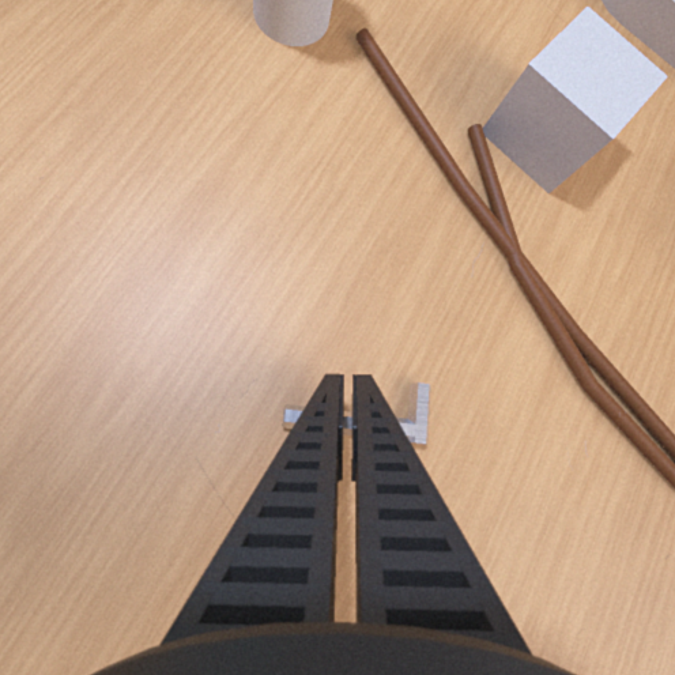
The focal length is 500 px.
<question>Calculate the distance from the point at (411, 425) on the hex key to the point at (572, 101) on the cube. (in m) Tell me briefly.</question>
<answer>roughly 0.101 m</answer>
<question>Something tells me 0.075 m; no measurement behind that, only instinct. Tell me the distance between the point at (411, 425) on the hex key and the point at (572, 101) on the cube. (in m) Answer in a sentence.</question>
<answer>My estimate is 0.101 m.</answer>
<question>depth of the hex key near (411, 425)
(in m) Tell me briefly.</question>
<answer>Roughly 0.137 m.</answer>
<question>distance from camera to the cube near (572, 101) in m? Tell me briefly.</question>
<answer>Estimated at 0.137 m.</answer>
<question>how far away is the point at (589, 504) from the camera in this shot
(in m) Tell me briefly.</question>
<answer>Around 0.147 m.</answer>
